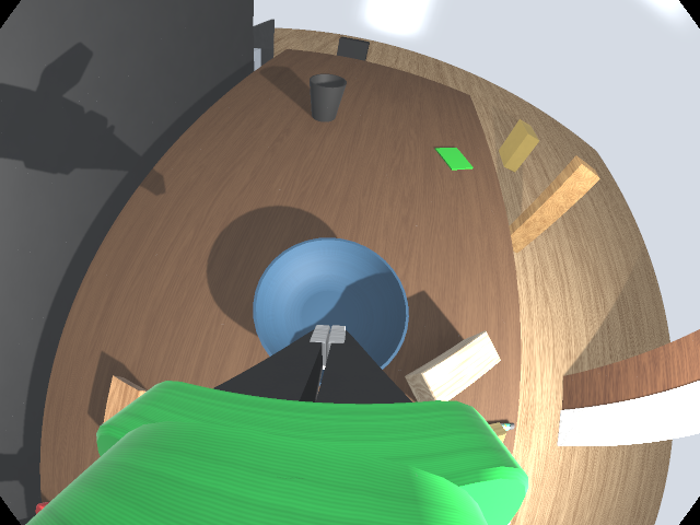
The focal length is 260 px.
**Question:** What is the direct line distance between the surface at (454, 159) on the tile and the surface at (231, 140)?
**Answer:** 0.433 m

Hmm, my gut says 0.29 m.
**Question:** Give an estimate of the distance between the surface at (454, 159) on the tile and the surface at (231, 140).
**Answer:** 0.433 m

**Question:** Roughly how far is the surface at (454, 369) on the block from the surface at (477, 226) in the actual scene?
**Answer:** 0.257 m

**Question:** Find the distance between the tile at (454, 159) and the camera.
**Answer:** 0.475 m

